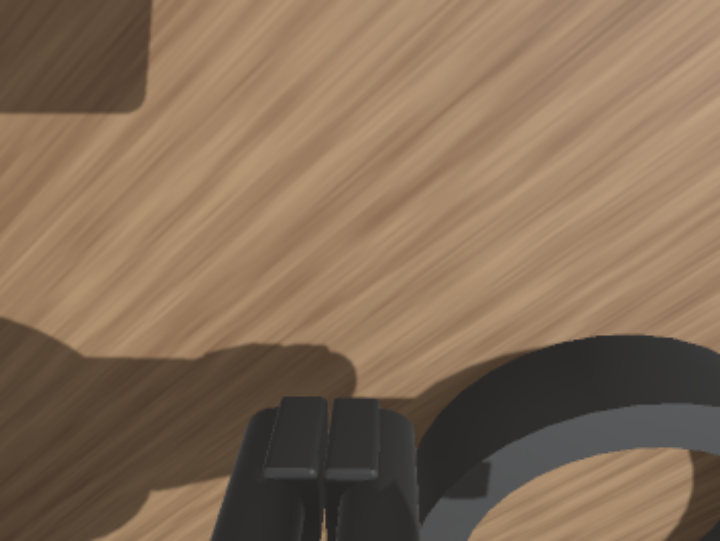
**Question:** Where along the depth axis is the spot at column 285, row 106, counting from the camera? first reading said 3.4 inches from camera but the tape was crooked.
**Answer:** Depth: 4.3 inches.

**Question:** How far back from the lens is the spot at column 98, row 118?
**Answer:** 4.4 inches.

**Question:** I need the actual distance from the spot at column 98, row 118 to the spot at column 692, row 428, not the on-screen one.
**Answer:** They're about 5 inches apart.

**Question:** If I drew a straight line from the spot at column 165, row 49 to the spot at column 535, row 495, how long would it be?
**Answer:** Roughly 5.3 inches.

